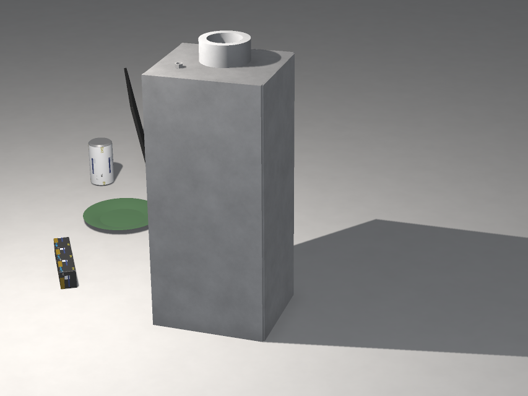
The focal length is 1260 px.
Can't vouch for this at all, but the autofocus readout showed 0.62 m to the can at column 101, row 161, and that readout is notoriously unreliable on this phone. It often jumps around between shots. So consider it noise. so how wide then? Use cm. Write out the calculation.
Distance ≈ 349.1 cm
Edge pixels: (89, 162), (112, 161)
Span in the image = √((112 - 89)² + (162 - 161)²) = 23 px
Physical span = distance × span in the image / focal length = 349.1 × 23 / 1260 = 6.4 cm
